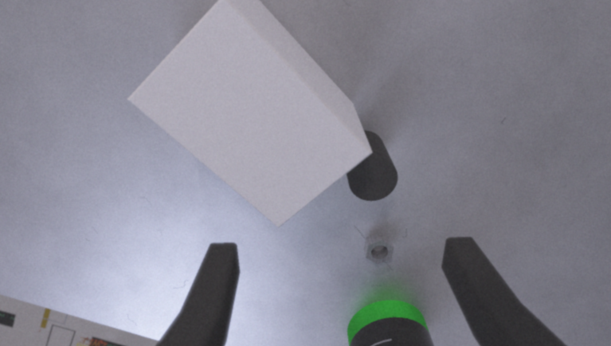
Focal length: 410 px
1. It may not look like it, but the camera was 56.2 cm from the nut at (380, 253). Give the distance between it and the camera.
56.2 cm
